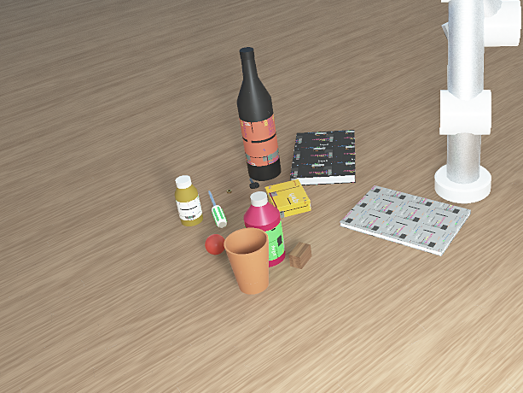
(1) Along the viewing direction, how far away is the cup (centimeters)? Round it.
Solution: approximately 111 centimetres
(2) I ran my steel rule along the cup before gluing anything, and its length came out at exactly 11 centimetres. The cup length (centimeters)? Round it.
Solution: 11 centimetres
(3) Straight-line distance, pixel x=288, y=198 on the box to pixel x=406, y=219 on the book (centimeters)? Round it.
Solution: approximately 24 centimetres
